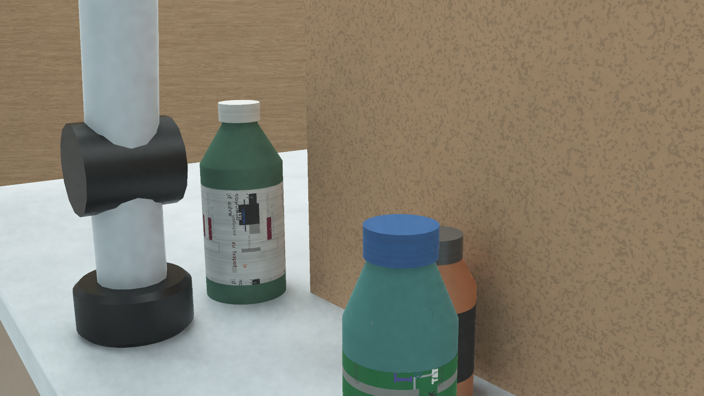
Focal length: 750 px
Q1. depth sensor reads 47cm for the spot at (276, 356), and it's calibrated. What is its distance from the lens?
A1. Seen from the camera, the spot at (276, 356) lies at a depth of 47cm.

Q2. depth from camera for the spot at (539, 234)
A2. The depth at the spot at (539, 234) is 38.9cm.

